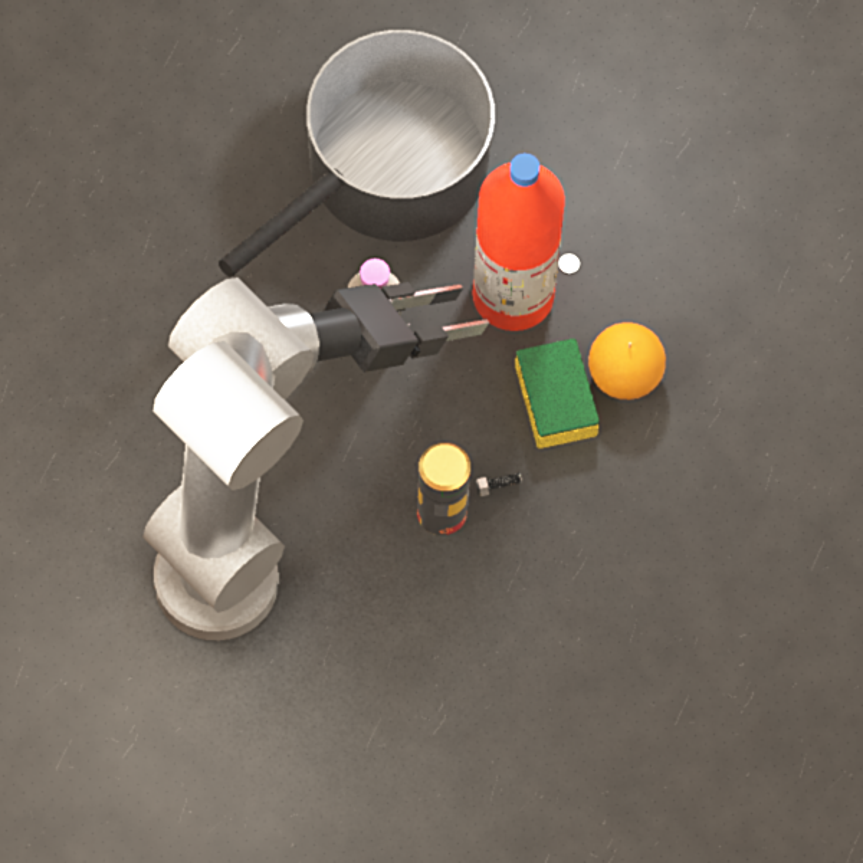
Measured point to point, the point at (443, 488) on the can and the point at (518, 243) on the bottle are 26cm apart.
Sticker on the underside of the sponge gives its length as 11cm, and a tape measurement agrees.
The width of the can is 5cm.
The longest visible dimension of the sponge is 11cm.
